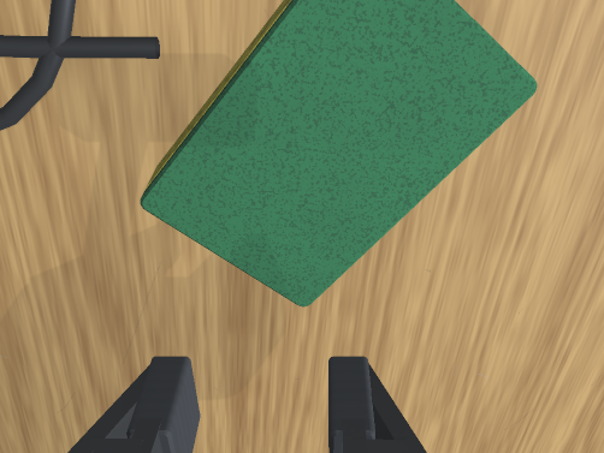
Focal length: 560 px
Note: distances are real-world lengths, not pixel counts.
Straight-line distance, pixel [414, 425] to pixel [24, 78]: 24 cm.
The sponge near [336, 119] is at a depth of 17 cm.
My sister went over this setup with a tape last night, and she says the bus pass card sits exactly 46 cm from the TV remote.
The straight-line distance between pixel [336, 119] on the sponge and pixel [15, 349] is 19 cm.
